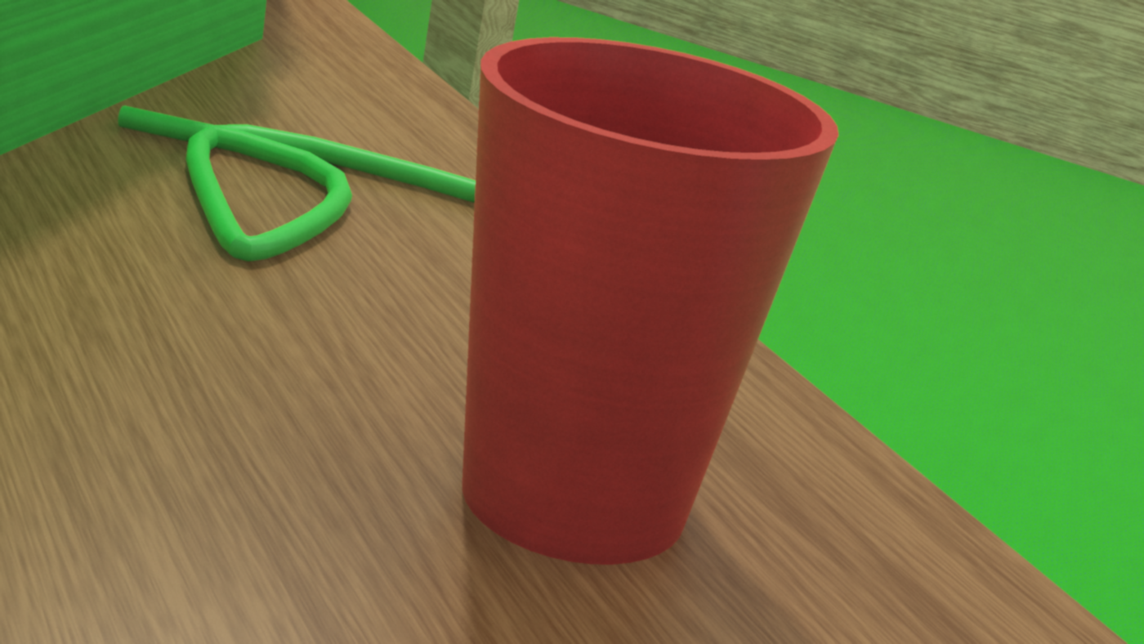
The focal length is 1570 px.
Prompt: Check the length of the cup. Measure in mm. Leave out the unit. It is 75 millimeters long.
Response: 75

